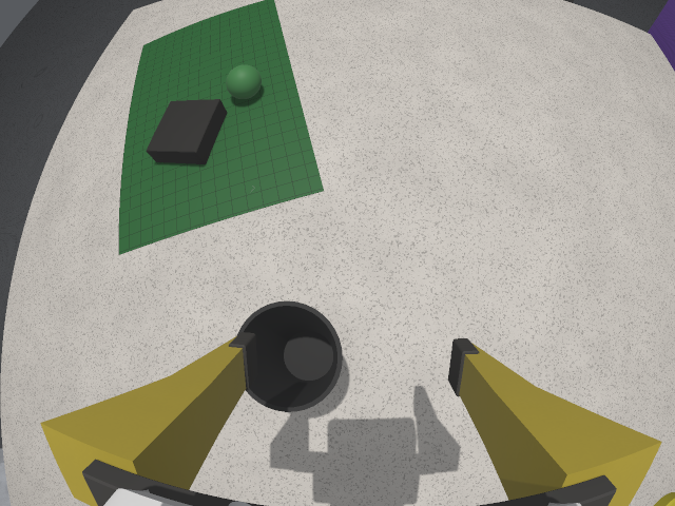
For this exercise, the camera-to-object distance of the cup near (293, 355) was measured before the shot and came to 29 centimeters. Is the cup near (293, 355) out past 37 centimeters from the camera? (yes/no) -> No
